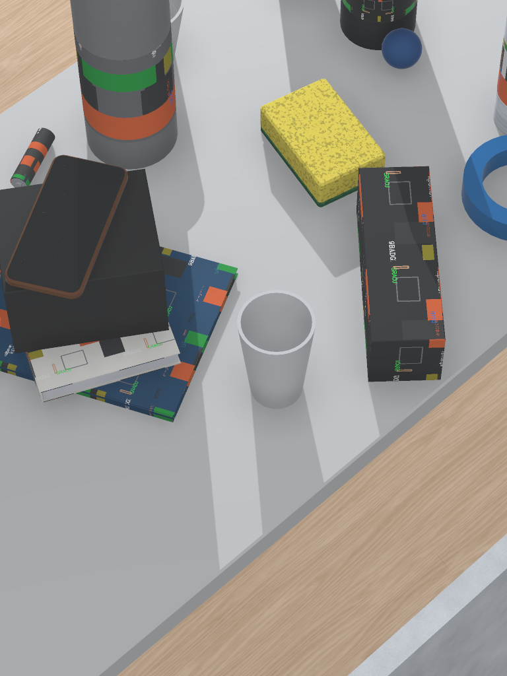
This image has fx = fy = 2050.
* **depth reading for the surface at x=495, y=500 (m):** 2.5
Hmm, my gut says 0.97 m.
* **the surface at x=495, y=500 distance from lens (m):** 2.5
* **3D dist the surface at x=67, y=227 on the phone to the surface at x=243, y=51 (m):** 0.37
